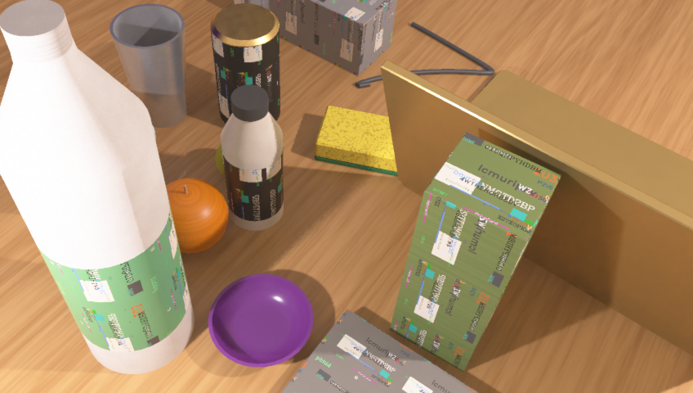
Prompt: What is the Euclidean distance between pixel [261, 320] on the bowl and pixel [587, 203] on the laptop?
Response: 28.2 cm.

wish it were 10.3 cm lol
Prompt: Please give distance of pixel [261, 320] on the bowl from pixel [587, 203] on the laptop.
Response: 28.2 cm.

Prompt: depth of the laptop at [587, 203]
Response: 46.8 cm.

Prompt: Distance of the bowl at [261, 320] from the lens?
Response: 56.9 cm.

